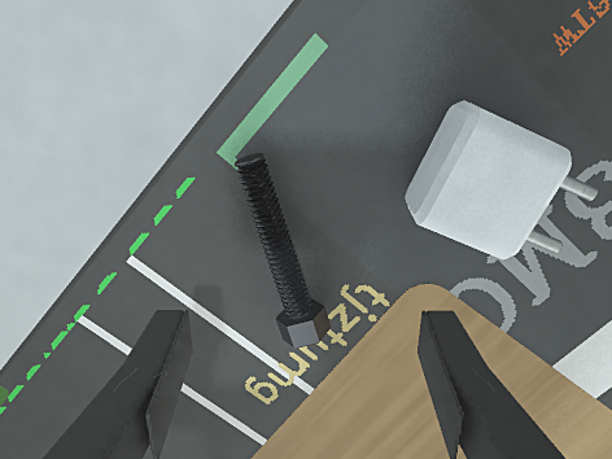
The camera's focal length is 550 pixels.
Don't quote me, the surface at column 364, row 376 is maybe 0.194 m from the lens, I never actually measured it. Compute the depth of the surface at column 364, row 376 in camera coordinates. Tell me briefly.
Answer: I'd say 0.208 m.
